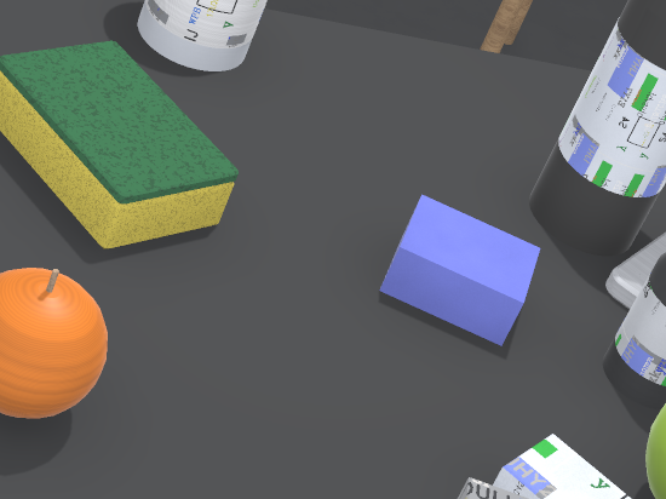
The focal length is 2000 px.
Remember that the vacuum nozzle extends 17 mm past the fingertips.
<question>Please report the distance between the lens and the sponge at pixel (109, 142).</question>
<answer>911 mm</answer>
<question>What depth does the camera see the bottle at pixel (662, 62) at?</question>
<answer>974 mm</answer>
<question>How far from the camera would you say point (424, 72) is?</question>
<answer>1130 mm</answer>
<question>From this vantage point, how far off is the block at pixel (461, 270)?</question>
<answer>939 mm</answer>
